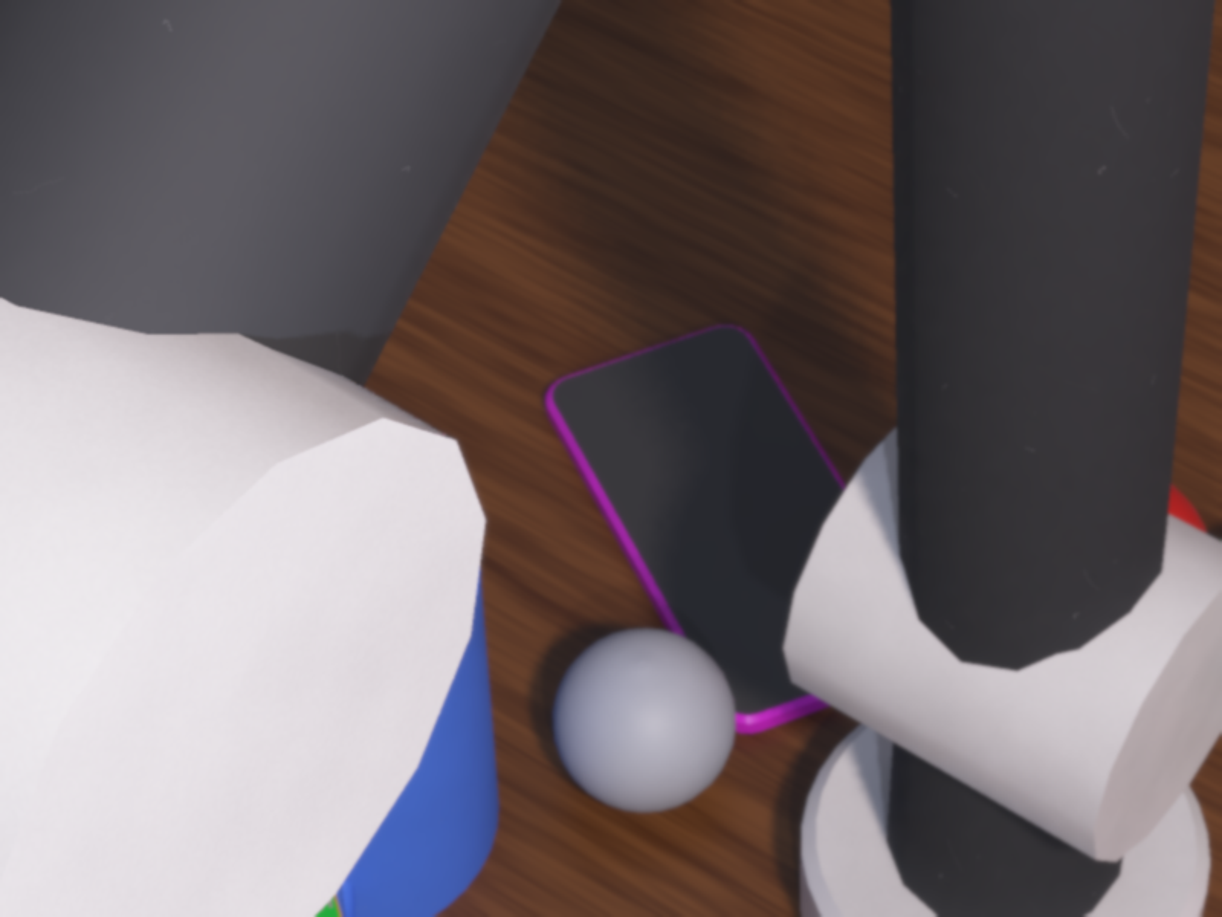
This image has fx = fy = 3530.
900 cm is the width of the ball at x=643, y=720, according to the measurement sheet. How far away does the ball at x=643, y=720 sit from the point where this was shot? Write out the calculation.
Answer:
900 cm can't be right, so I'll go by the picture.
Physical size ≈ 5.2 cm
Edges: (575, 662), (713, 778)
Apparent size = √((713 − 575)² + (778 − 662)²) = 180 px
Distance = focal length × physical size / apparent size = 3530 × 5.2 / 180 = 102.0 cm
